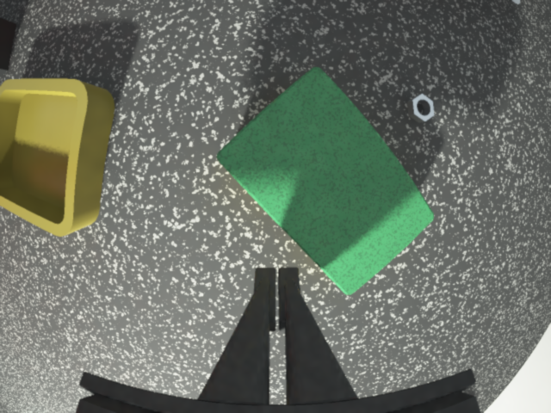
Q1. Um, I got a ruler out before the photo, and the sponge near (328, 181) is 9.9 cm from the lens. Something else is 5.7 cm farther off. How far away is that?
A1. 15.6 cm.

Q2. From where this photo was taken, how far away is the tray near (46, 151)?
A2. Roughly 11.6 cm.

